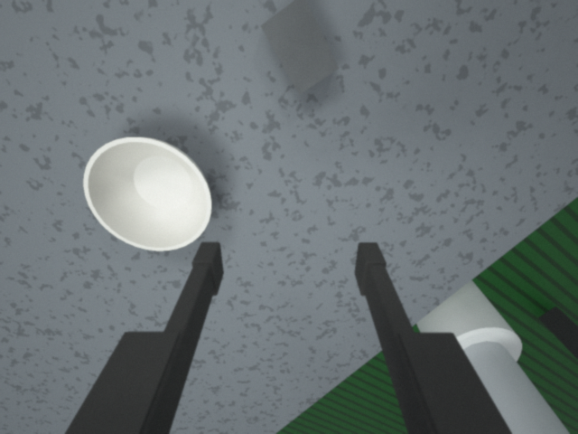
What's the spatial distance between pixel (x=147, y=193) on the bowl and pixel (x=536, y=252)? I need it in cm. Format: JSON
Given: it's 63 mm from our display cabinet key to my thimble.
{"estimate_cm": 153.1}
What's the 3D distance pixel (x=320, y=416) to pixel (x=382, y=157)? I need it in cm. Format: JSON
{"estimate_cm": 197.8}
